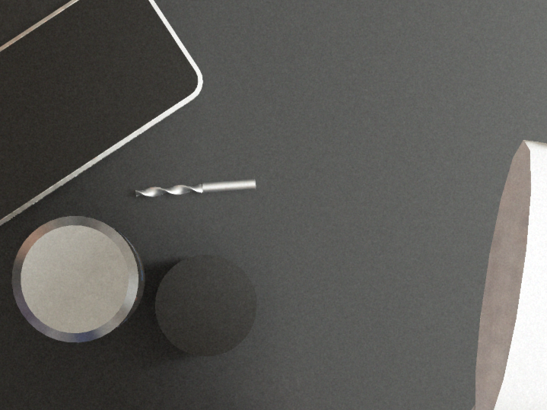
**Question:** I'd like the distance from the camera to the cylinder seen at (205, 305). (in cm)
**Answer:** 109.9 centimeters

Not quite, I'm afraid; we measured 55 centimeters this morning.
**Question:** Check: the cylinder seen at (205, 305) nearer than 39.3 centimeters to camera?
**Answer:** No

